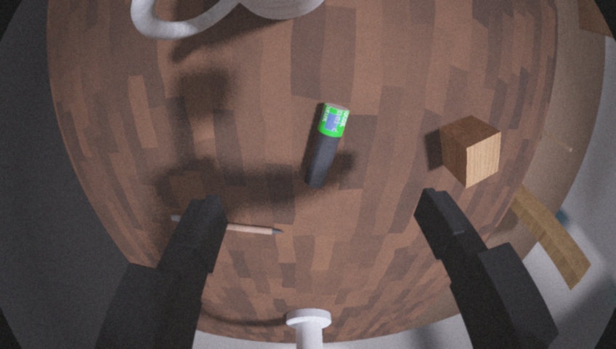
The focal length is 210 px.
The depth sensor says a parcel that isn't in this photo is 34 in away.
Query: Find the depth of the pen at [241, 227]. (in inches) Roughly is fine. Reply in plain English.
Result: Along the camera's viewing axis, the pen at [241, 227] is 8 in out.
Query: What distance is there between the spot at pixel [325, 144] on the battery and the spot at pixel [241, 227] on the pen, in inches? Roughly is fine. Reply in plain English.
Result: The spot at pixel [325, 144] on the battery and the spot at pixel [241, 227] on the pen are 5 in apart.
